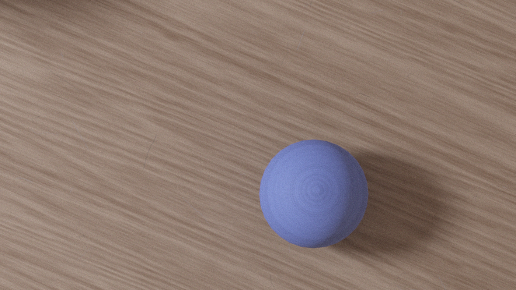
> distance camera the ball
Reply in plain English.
The camera is separated from the ball by 74 centimetres.
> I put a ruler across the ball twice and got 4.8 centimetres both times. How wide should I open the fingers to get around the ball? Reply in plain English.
The width across the ball works out to 4.8 centimetres.
